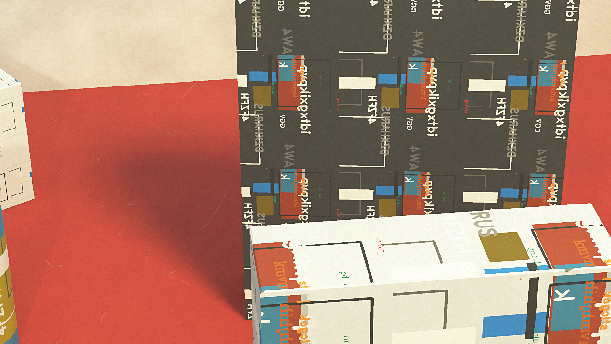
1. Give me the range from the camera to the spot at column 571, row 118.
about 124 cm
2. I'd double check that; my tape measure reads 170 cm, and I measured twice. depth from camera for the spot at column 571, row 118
170 cm
